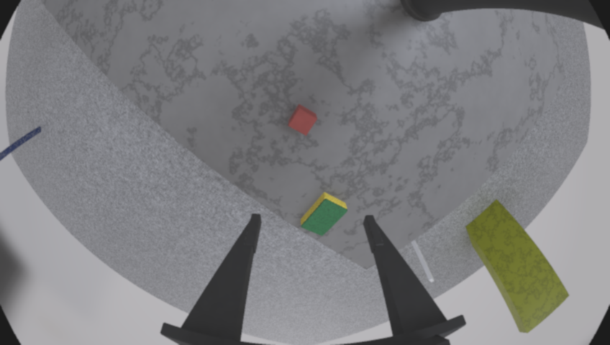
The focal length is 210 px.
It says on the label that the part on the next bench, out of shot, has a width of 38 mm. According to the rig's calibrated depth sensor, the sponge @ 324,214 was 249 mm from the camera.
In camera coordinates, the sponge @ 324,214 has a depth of 249 mm.
